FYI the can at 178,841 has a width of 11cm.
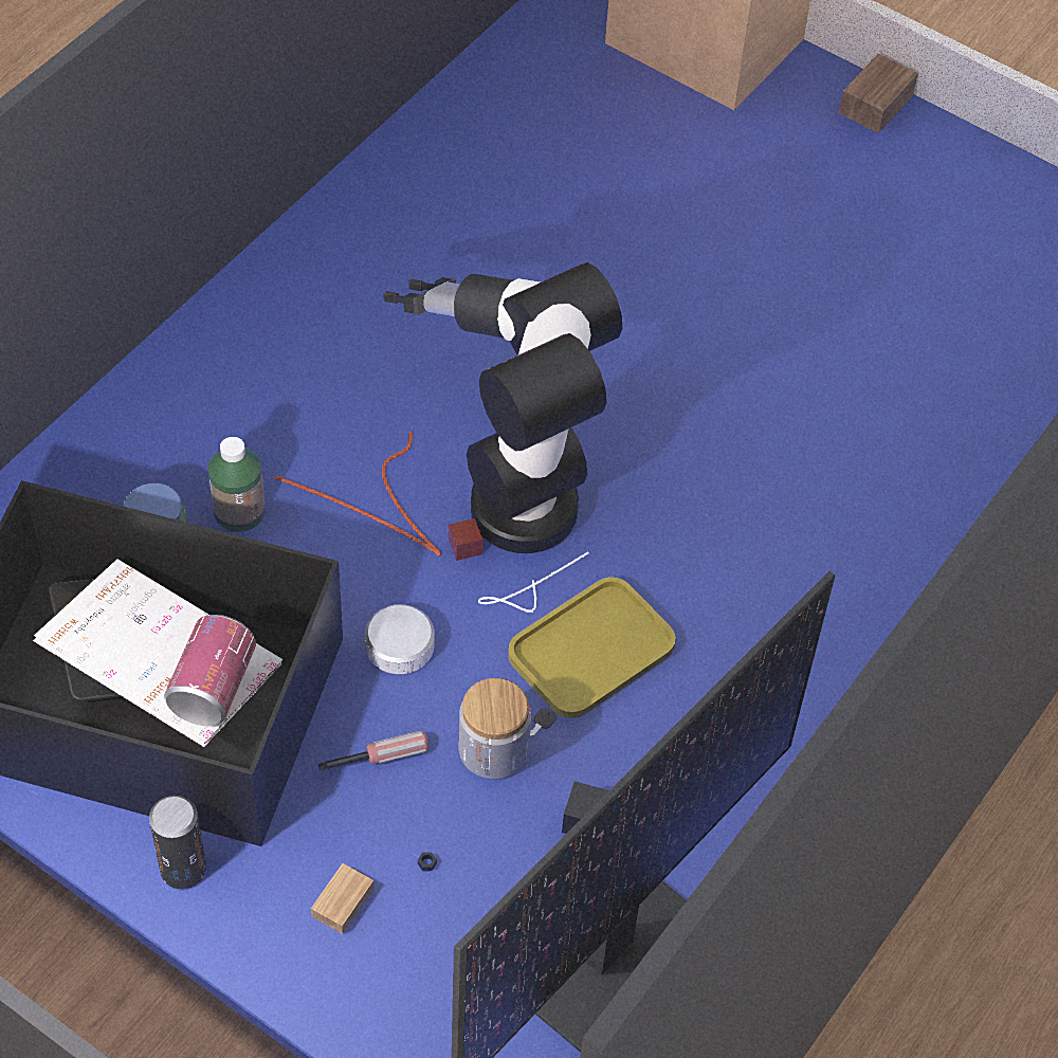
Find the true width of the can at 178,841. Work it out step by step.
Actual size ~ 11.0 cm (your figure)
There's nothing to calculate: the width is 11.0 cm.
